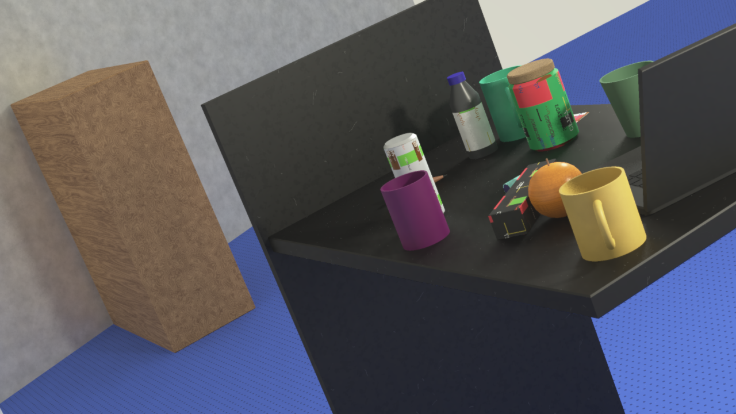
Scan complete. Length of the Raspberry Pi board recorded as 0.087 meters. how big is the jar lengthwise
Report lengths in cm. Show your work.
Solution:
Depth ≈ 191.3 cm
Edge pixels: (528, 63), (556, 147)
Apparent size = sqrt((556 - 528)^2 + (147 - 63)^2) = 89 px
Focal length ≈ 1180 px
Real size = depth * apparent size / focal length = 191.3 * 89 / 1180 = 14.4 cm
